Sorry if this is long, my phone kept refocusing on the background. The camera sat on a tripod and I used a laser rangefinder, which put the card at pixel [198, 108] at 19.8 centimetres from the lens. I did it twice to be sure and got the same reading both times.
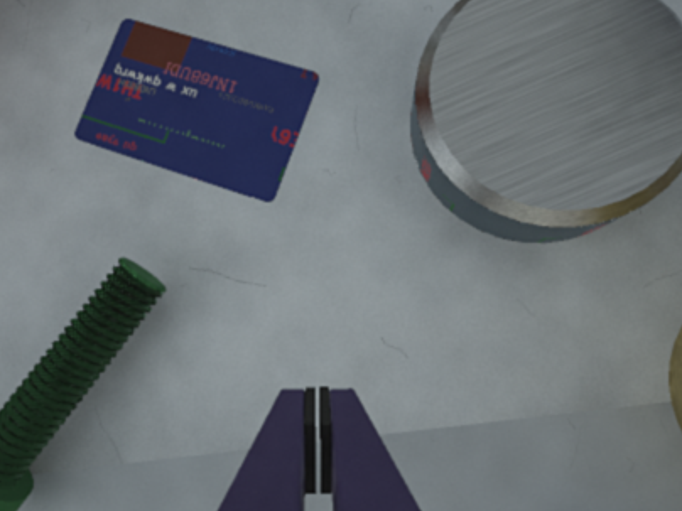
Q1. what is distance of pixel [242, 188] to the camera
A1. about 19.2 centimetres

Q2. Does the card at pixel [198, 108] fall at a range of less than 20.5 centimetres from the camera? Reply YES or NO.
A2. YES

